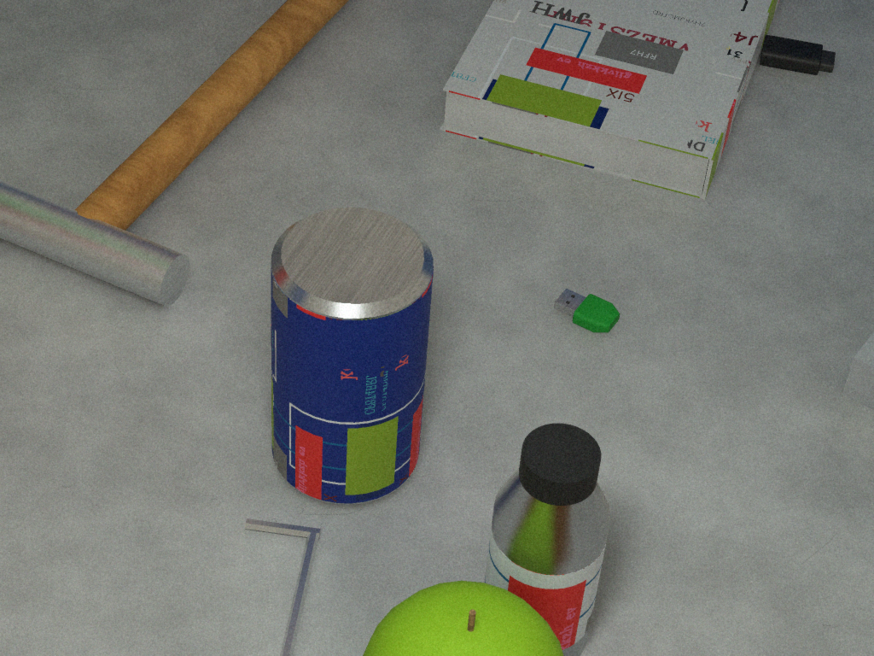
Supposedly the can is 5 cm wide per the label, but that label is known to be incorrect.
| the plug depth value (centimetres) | 106 |
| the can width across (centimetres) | 6 |
